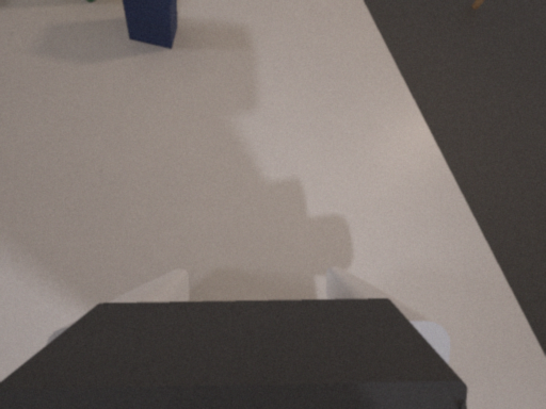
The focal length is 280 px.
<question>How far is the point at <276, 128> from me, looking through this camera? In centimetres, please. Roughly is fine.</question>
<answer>around 20 cm</answer>
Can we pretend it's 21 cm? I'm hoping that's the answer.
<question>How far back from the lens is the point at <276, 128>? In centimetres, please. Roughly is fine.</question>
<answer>around 20 cm</answer>
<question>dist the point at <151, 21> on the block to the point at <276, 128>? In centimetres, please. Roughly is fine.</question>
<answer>around 11 cm</answer>
